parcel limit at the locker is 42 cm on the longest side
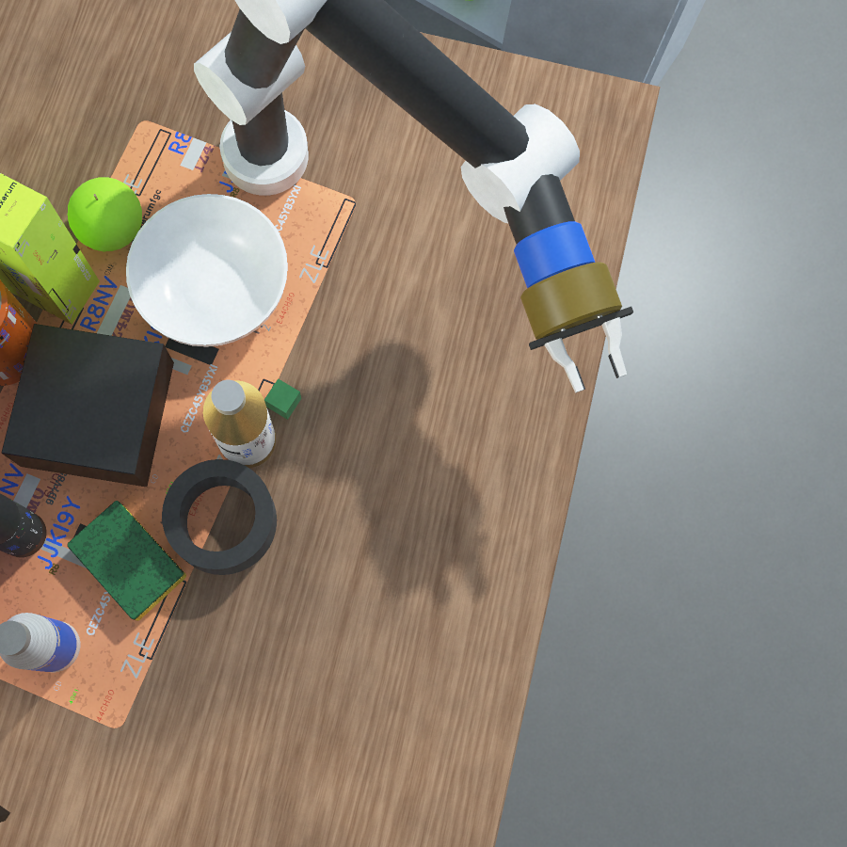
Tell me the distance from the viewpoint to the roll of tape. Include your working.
Physical size: about 11.7 cm
Endpoints: (179, 475), (261, 557)
Apparent size = sqrt((261 - 179)^2 + (557 - 475)^2) = 116 px
Focal length: about 1090 px
Distance = focal length * physical size / apparent size = 1090 * 11.7 / 116 = 109.9 cm
